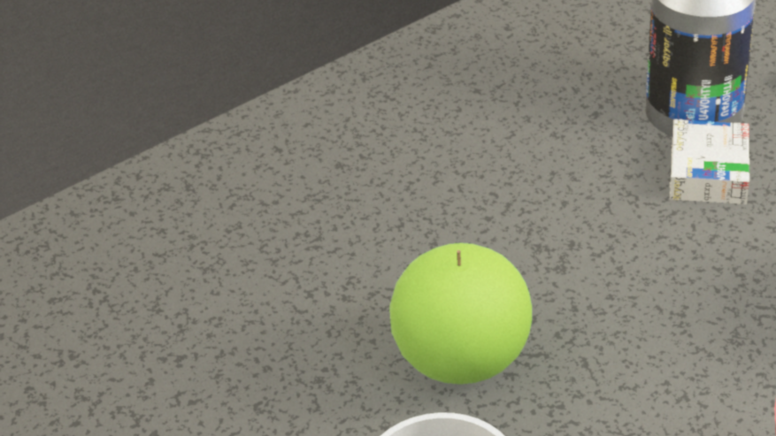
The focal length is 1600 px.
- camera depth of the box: 1.045 m
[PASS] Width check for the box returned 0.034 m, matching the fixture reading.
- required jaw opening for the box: 0.034 m
